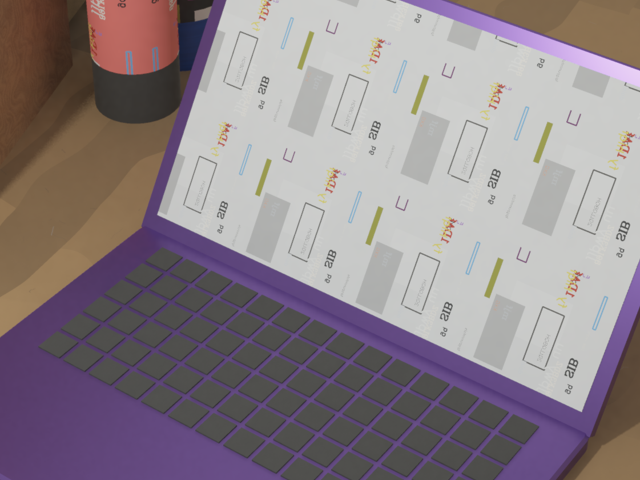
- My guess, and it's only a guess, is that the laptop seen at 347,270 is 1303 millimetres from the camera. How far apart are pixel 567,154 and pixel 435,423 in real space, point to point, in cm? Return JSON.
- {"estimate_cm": 16.2}
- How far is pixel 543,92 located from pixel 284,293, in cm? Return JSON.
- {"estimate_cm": 19.8}
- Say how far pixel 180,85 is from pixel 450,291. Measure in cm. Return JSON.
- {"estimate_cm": 33}
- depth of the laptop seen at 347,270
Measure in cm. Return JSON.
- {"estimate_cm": 98.2}
